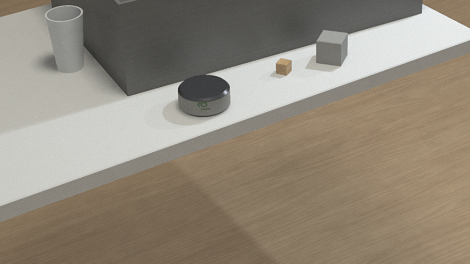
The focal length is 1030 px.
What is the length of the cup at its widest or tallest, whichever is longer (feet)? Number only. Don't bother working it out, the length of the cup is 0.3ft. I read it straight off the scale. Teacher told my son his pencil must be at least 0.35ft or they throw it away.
0.3

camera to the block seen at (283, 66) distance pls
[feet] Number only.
4.5

